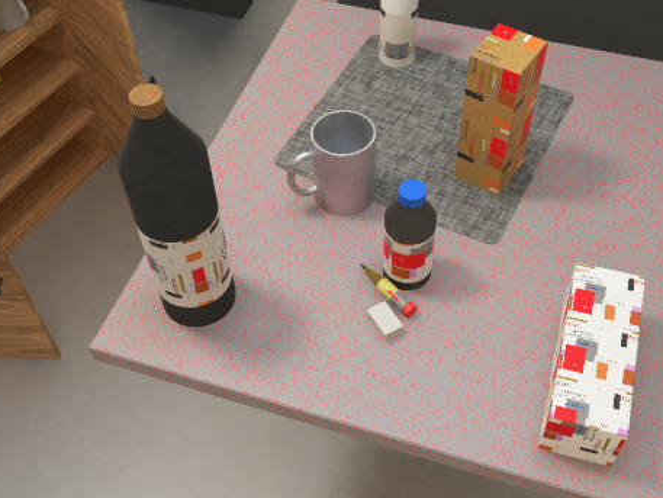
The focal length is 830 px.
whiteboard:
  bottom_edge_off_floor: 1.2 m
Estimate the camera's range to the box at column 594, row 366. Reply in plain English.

0.841 m from the camera.

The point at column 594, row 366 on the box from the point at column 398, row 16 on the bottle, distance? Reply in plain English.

roughly 0.582 m

